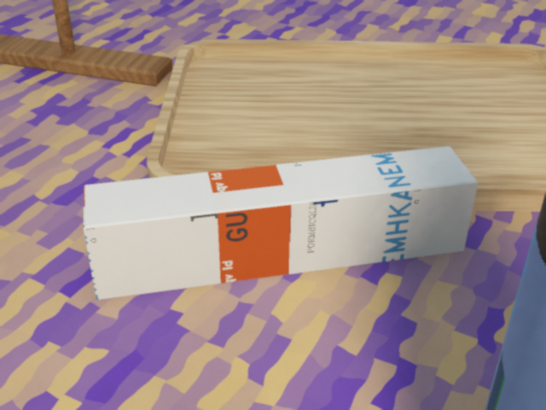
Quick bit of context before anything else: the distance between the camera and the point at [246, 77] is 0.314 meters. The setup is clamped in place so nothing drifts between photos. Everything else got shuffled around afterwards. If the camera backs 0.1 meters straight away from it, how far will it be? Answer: 0.414 meters.
